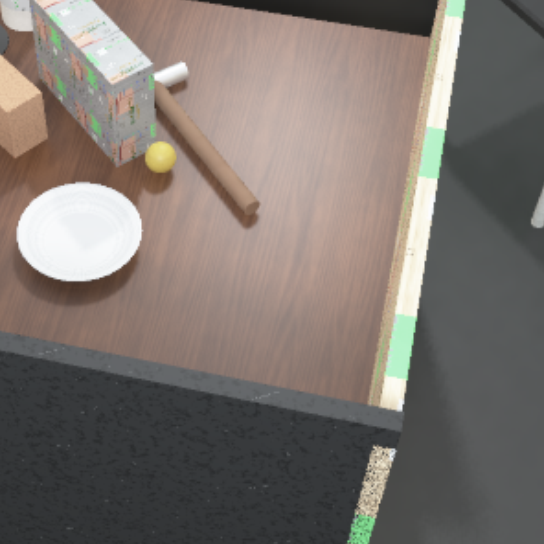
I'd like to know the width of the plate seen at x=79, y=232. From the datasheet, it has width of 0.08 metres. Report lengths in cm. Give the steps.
Actual span ≈ 8.0 cm, as given
Answer: 8.0 cm
